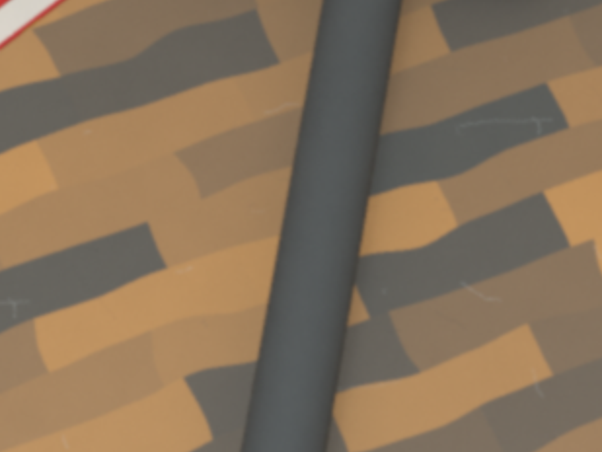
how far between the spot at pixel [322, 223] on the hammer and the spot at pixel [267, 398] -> Roughly 62 millimeters in a straight line.
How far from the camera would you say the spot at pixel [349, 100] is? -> Around 1215 millimeters.
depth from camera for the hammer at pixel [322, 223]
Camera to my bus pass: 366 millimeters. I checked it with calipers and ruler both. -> Estimated at 1192 millimeters.
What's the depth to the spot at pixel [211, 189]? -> Looks like 1229 millimeters.
